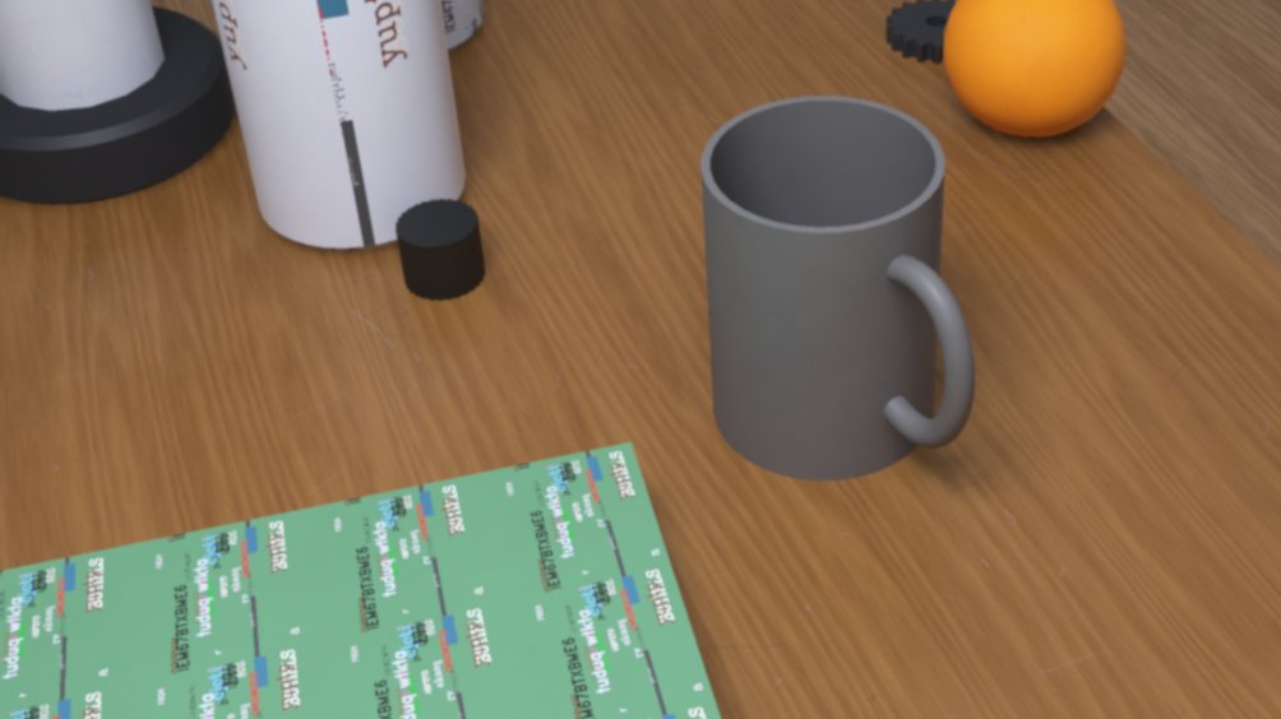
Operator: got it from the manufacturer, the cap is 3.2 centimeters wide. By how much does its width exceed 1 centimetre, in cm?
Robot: 2.2 centimetres
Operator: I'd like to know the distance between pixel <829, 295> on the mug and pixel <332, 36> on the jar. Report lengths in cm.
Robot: 22.8 centimetres
